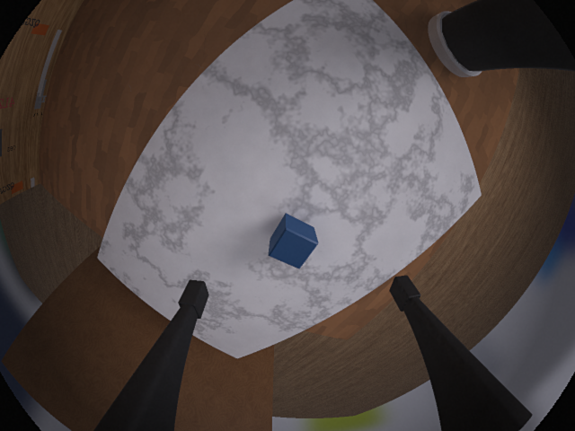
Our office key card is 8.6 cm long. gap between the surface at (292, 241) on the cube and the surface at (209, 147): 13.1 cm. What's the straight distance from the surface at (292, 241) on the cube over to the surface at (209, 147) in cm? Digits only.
13.1
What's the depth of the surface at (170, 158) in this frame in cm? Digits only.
19.9
